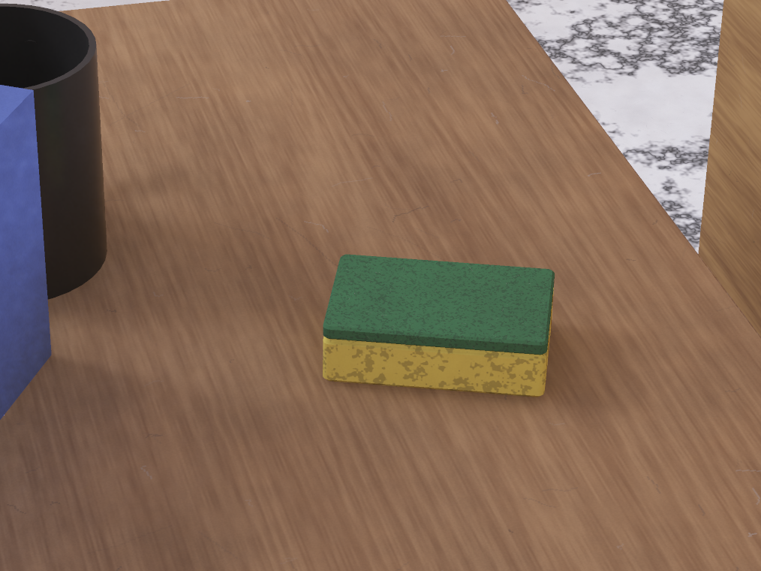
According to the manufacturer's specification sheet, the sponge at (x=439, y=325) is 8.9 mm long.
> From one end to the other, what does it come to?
I think there's been a mix-up: it looks like 8.9cm, not 8.9 mm.
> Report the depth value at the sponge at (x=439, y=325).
93.8cm
